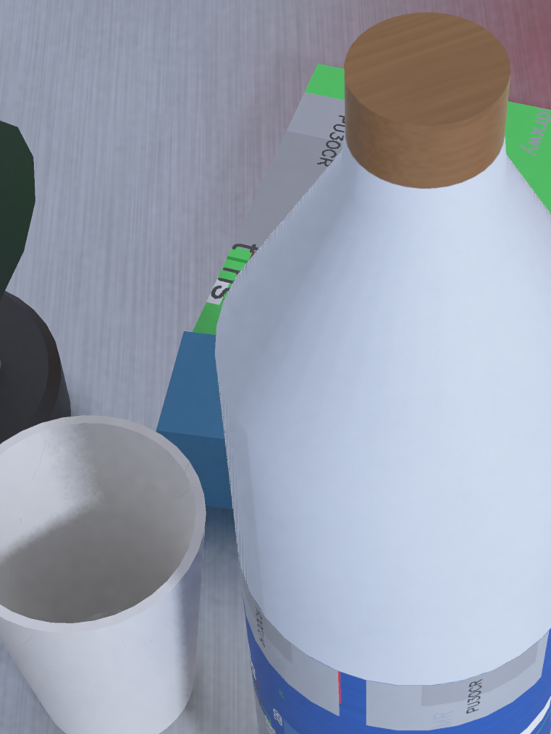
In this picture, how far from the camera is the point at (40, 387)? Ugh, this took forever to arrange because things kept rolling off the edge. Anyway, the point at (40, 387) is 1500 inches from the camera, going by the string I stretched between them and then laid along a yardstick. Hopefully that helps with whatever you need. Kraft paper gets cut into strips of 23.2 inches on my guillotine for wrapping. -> 1500 inches can't be right. It looks like about 24.1 inches.
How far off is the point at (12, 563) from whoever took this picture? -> 21.3 inches.
